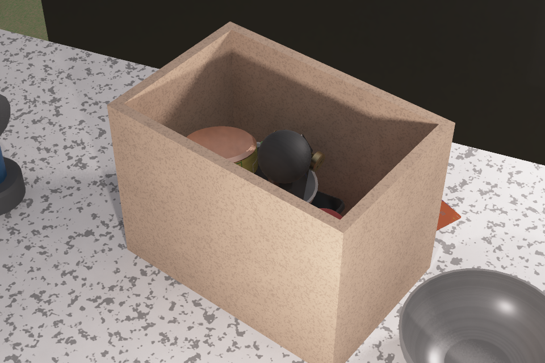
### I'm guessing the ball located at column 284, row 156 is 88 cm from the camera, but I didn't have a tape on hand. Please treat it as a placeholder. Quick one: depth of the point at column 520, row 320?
~104.1 cm

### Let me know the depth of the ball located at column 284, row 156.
~98.2 cm

